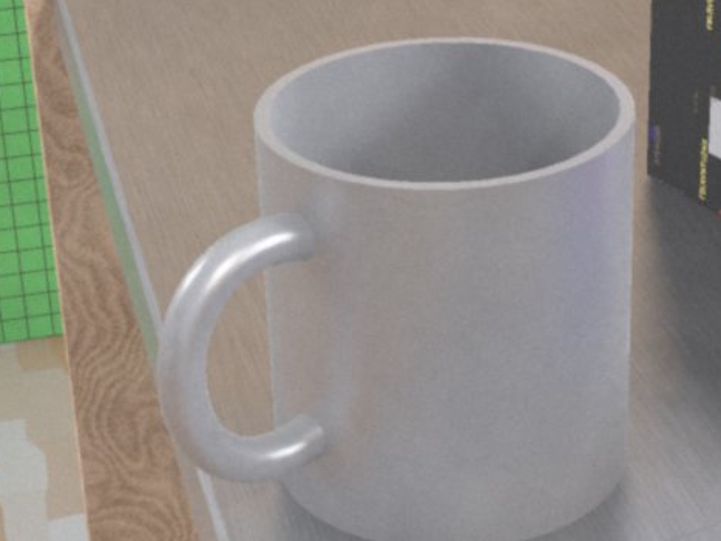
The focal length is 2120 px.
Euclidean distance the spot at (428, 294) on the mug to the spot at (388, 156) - 7.6 cm
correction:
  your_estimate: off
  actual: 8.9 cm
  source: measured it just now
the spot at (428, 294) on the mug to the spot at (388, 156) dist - 8.9 cm
